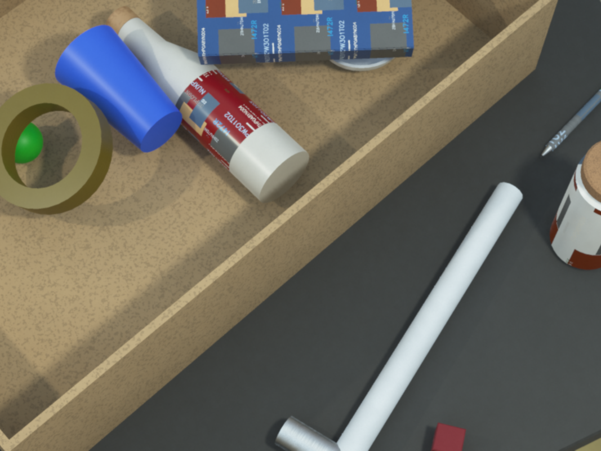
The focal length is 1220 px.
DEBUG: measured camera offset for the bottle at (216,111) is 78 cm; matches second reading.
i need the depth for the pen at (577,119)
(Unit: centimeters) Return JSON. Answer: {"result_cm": 82.5}
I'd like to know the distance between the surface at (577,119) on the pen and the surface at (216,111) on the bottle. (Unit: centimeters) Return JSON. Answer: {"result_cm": 24.5}
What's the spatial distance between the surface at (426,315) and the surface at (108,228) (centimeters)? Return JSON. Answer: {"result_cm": 21.2}
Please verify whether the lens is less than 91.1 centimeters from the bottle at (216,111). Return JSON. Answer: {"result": true}
